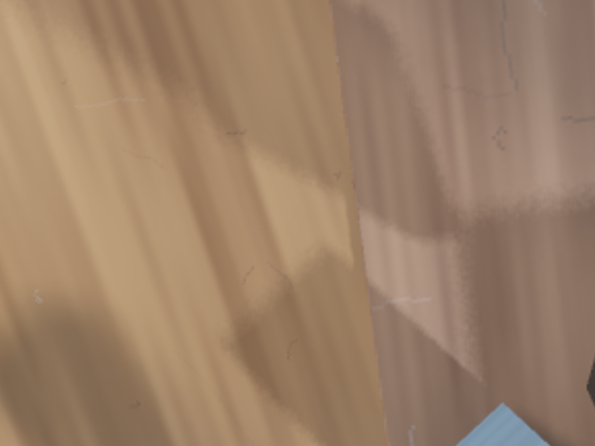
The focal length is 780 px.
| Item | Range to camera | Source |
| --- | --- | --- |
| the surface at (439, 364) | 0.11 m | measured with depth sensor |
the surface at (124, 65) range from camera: 0.1 m
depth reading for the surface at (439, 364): 0.11 m
